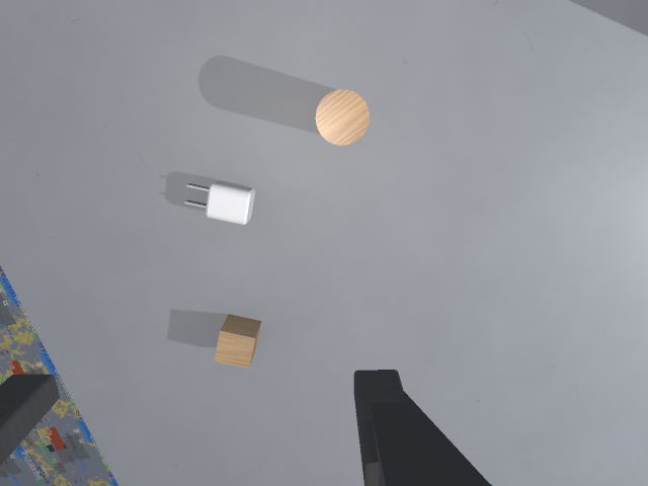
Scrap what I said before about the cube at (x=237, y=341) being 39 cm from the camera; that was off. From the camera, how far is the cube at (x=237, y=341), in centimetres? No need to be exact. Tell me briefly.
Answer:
33 cm or so.
